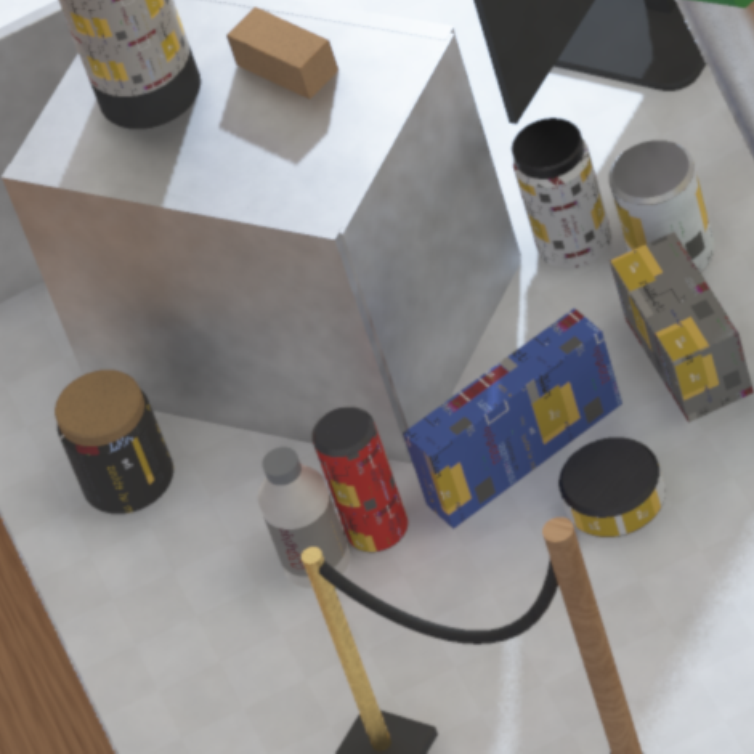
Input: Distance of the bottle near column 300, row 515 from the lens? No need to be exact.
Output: 4 m.
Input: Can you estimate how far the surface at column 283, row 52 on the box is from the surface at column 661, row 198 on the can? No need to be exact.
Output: 0.3 m.
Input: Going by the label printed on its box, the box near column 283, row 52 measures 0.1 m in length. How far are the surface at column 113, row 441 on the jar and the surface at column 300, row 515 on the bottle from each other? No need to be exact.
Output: 0.2 m.
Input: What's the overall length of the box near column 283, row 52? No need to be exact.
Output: 0.1 m.
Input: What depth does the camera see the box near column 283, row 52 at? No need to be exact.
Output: 4.2 m.
